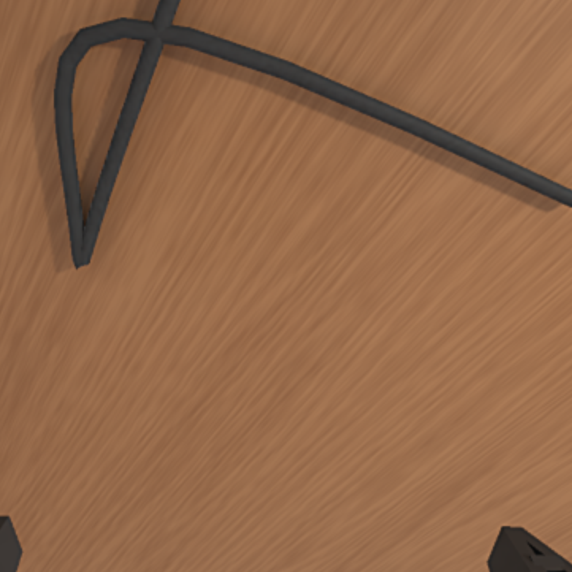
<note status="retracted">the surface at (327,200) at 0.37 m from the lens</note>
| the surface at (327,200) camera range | 0.2 m. |
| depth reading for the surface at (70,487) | 0.28 m. |
